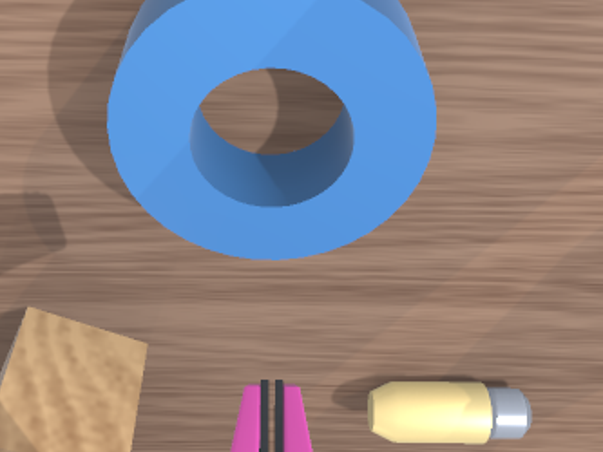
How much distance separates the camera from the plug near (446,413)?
20.3 centimetres.
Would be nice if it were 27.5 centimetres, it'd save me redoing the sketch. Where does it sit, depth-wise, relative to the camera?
20.3 centimetres.
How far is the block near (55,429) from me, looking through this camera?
16.5 centimetres.
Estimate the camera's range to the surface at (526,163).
16.1 centimetres.
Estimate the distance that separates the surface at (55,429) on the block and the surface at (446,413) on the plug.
11.5 centimetres.
